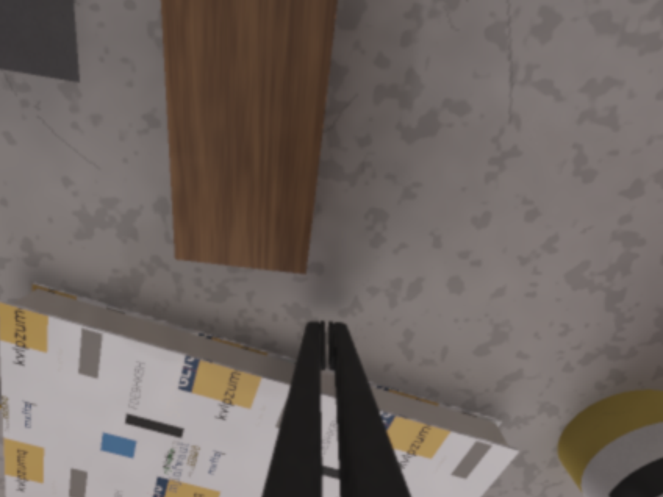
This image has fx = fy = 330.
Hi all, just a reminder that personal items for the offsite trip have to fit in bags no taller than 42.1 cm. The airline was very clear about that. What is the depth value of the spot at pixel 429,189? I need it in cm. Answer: 10.7 cm
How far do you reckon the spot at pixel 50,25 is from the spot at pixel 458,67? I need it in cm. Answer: 10.7 cm
